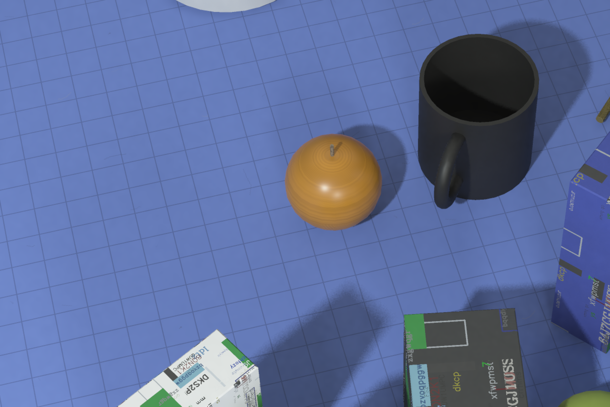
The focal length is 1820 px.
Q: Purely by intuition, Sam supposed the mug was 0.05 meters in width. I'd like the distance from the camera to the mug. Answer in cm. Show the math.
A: Actual size ≈ 7.8 cm
Endpoints: (418, 120), (535, 123)
Size in the image = √((535 - 418)² + (123 - 120)²) = 117 px
Distance = focal length · actual size / size in the image = 1820 · 7.8 / 117 = 121.3 cm
